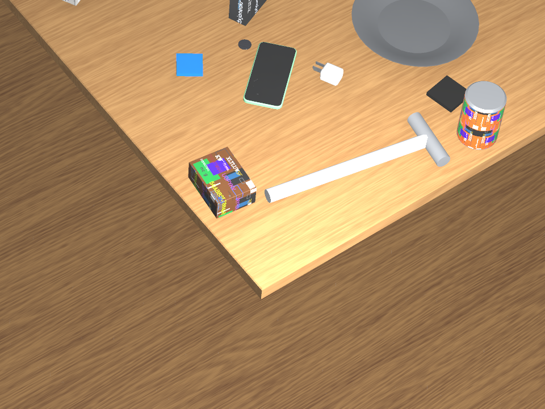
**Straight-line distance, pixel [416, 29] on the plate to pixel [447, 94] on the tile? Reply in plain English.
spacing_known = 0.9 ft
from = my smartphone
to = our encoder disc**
Straight-line distance, pixel [416, 29] on the plate to pixel [447, 94] on the tile: 0.5 ft.

